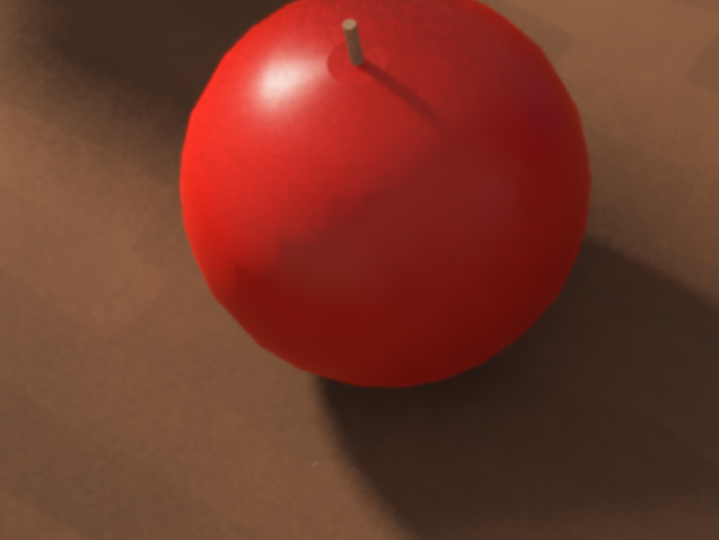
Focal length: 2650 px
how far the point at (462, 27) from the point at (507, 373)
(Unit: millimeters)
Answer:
76
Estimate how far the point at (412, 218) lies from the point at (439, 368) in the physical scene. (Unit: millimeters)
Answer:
37
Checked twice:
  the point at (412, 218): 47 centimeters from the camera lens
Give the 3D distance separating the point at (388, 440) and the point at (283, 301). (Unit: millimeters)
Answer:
48
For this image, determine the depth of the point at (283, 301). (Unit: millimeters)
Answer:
482
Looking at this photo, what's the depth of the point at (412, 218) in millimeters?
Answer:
470
